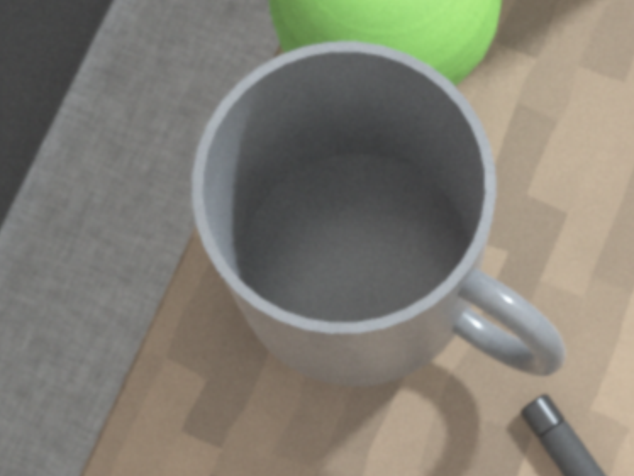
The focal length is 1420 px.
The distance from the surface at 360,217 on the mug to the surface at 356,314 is 3.5cm.
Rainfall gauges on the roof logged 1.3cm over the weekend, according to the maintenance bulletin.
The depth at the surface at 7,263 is 130.2cm.
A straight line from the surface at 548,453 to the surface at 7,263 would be 90.2cm long.
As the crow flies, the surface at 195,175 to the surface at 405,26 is 9.2cm.
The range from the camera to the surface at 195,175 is 40.8cm.
